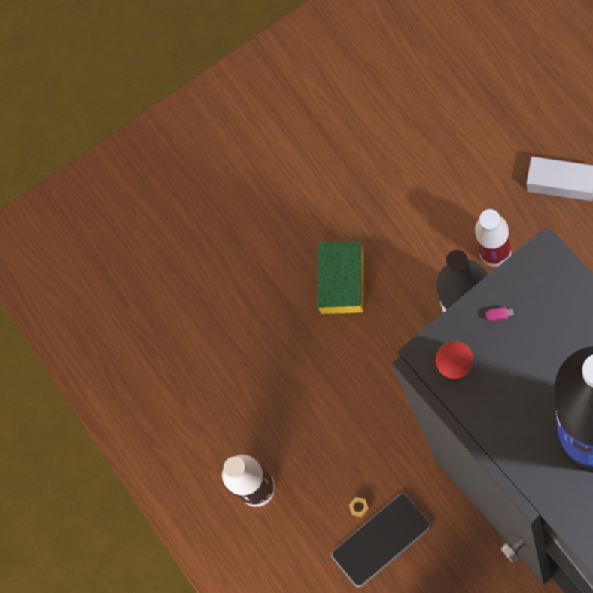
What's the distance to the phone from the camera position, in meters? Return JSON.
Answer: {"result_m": 2.51}
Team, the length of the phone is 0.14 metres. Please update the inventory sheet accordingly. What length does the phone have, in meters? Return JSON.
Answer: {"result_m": 0.14}
